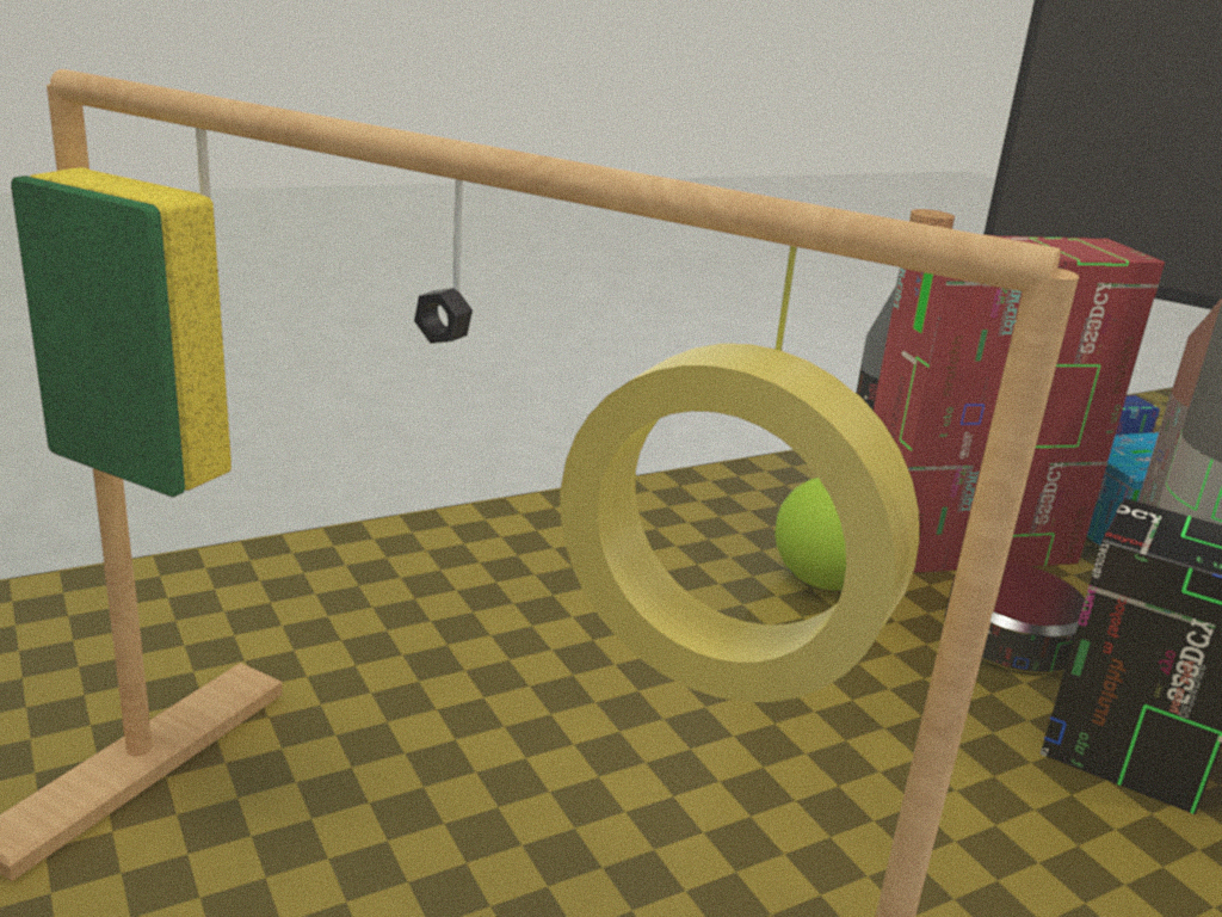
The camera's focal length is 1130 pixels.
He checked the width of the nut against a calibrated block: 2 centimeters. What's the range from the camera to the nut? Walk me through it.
True size: about 2.0 cm, as given
Edges: (414, 318), (472, 312)
Size in pixels = sqrt((472 - 414)^2 + (318 - 312)^2) = 58 px
Distance = focal length * true size / size in pixels = 1130 * 2.0 / 58 = 39.0 cm
